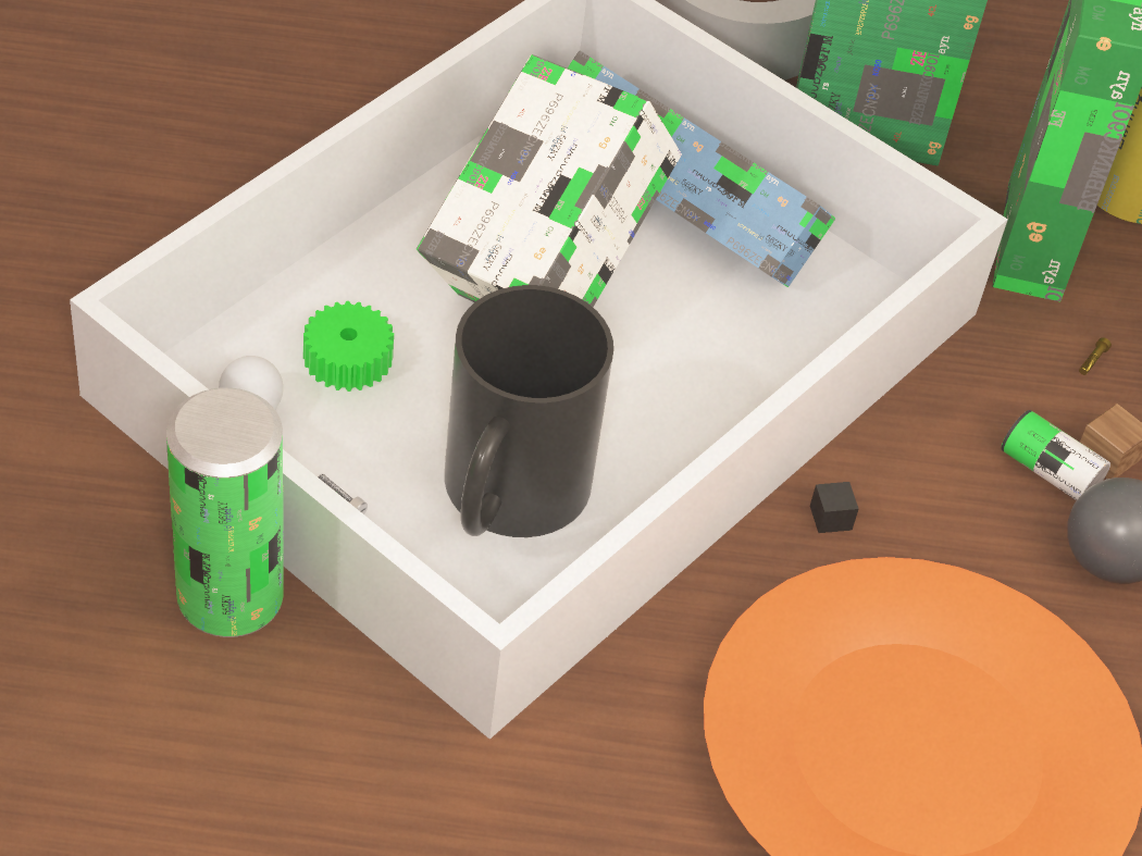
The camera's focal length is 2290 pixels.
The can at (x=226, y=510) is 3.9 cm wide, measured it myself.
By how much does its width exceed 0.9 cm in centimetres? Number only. 3
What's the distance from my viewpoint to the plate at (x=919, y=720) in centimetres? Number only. 83.8
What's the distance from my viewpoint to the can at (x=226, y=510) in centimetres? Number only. 79.4
